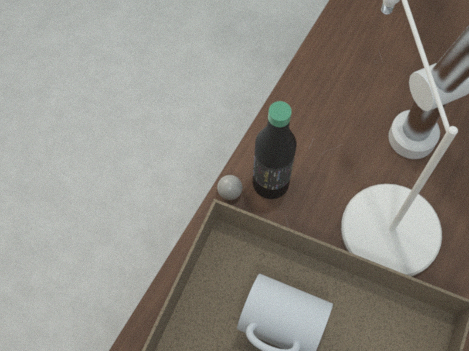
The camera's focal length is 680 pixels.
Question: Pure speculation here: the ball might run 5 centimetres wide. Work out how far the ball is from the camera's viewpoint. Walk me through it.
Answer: Physical size ≈ 3.9 cm
Opposite edges: (217, 187), (242, 187)
Size in pixels = 242 − 217 = 25 px
Depth = focal length × physical size / size in pixels = 680 × 3.9 / 25 = 106.1 cm
